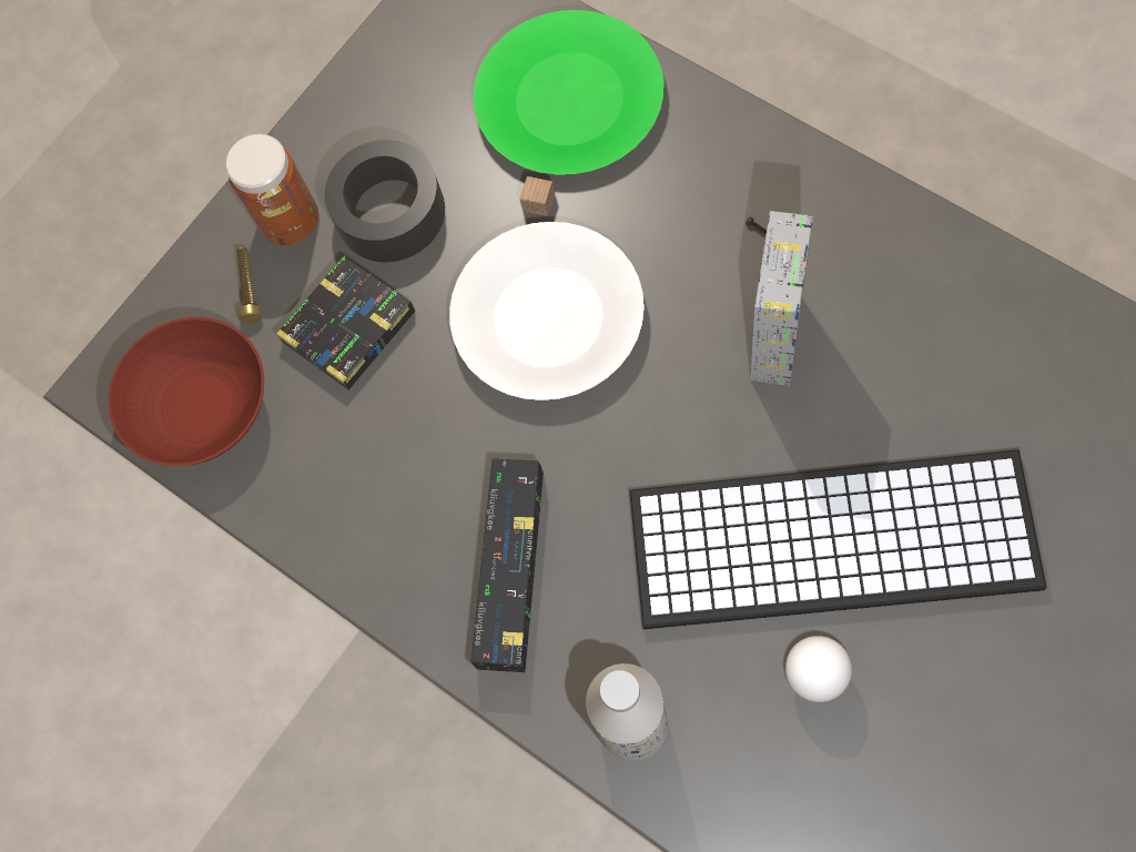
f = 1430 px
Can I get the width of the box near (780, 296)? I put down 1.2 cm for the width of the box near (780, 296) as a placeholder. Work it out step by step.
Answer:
Distance ≈ 121.1 cm
Opposite edges: (756, 294), (801, 300)
Size in the image = √((801 - 756)² + (300 - 294)²) = 45 px
Real size = distance · size in the image / focal length = 121.1 · 45 / 1430 = 3.8 cm
